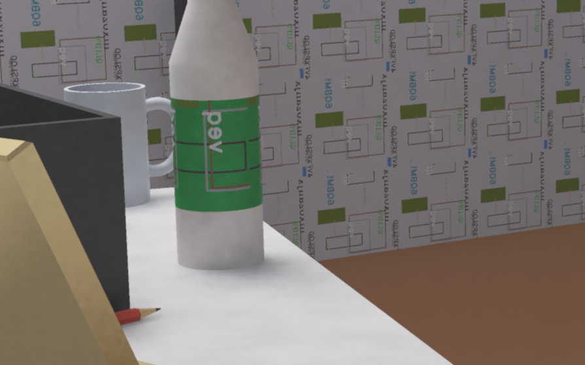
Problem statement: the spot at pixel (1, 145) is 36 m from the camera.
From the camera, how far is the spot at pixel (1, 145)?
Roughly 35.9 centimetres. The 36 m figure must have the wrong number or unit.
